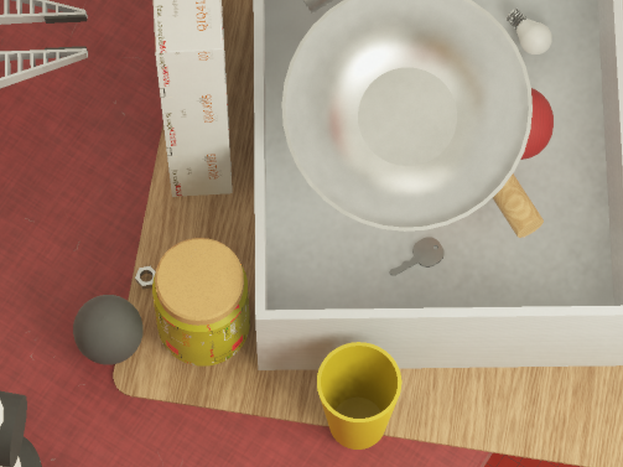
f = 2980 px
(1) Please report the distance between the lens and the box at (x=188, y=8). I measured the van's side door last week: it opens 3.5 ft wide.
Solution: 7.3 ft.
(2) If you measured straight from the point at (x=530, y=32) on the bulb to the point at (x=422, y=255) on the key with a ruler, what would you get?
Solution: 0.7 ft.
